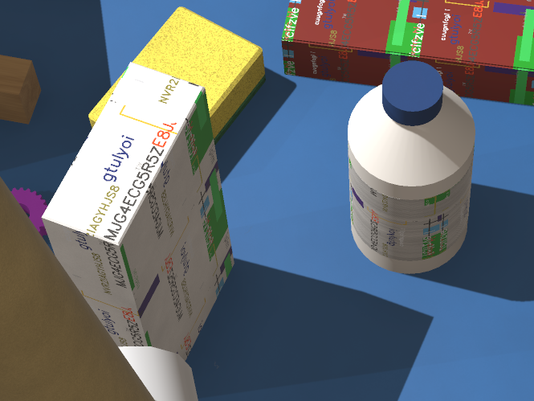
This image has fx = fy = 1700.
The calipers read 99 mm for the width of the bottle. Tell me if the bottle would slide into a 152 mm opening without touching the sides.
Yes
